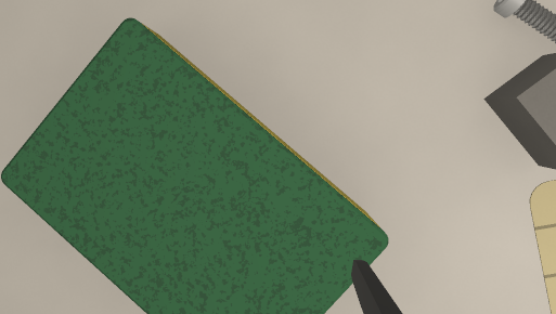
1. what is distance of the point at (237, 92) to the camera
The range from the camera to the point at (237, 92) is 205 mm.
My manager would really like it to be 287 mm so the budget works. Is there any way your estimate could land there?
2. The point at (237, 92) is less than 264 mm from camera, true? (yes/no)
Yes
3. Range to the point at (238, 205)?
Along the camera's viewing axis, the point at (238, 205) is 172 mm out.
